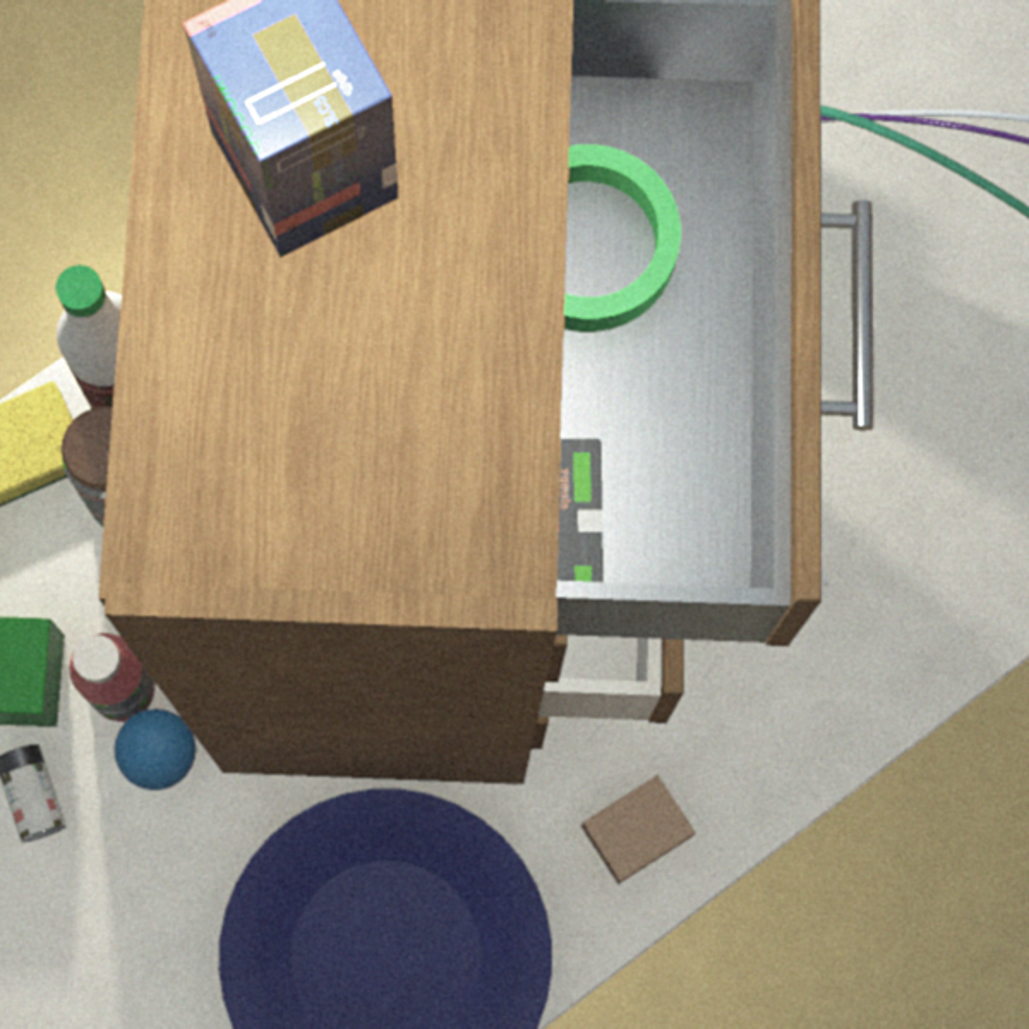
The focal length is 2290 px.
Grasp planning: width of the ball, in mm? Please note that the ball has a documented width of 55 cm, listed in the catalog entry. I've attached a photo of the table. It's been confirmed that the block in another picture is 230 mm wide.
Roughly 55 mm. The 55 cm figure must have the wrong number or unit.
